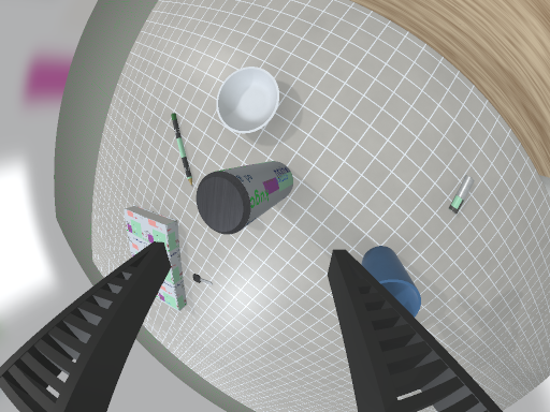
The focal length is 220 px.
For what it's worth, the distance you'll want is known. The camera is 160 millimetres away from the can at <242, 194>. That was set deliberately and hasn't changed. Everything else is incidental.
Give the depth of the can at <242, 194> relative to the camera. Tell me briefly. 160 millimetres.
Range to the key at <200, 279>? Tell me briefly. Depth: 395 millimetres.
